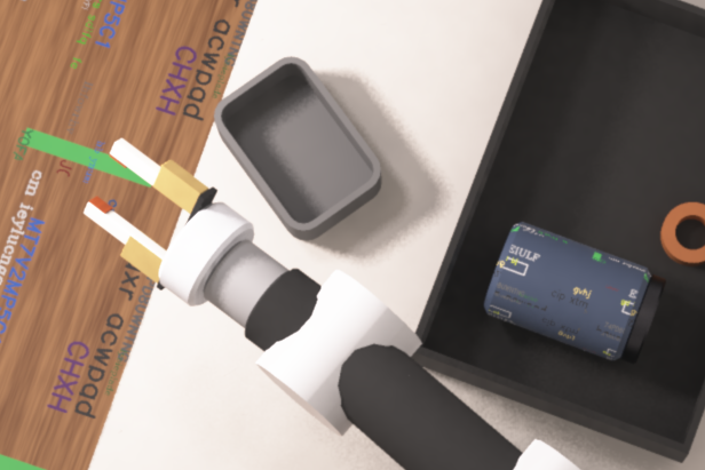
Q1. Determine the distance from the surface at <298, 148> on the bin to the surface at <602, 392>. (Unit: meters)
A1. 0.35 m or so.

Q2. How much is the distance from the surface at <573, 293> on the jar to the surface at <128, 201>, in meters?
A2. Approximately 1.04 m.

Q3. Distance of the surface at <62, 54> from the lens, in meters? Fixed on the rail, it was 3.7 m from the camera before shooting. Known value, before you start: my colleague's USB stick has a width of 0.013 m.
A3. Depth: 3.7 m.

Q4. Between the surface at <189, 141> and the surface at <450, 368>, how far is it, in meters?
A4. I get 0.99 m.

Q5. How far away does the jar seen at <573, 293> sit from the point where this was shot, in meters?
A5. 2.73 m from the camera.

